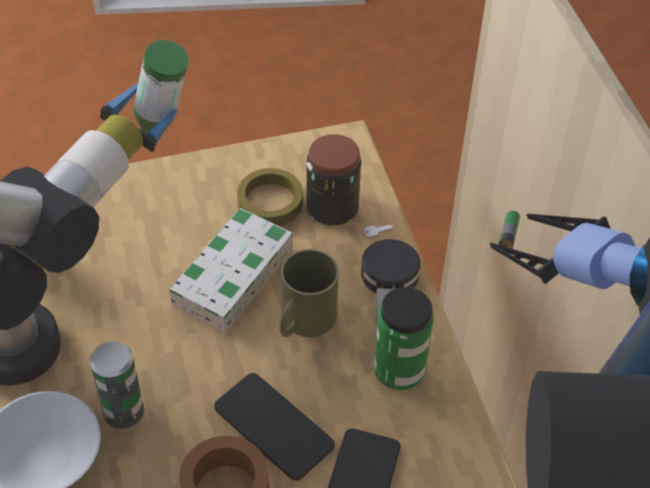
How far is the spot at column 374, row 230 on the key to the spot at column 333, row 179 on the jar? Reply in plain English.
They're about 12 cm apart.
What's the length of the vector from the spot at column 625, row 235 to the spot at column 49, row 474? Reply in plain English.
Around 77 cm, point to point.
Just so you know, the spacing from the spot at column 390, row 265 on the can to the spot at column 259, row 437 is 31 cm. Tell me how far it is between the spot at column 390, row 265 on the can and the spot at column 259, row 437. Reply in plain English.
31 cm
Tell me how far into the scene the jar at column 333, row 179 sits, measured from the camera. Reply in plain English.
Depth: 158 cm.
